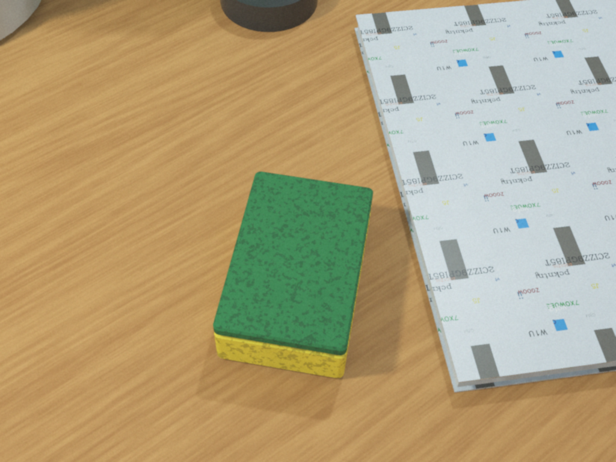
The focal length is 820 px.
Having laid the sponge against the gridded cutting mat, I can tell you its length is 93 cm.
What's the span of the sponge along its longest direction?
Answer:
It looks closer to 93 millimetres, so I'd double-check that 93 cm.
